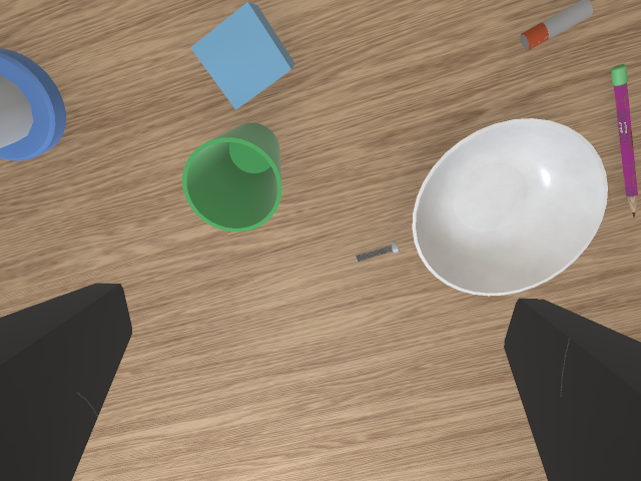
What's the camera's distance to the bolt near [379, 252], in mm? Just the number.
423

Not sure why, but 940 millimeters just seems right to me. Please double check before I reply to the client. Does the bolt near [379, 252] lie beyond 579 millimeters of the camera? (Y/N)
N

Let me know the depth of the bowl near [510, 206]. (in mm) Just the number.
406

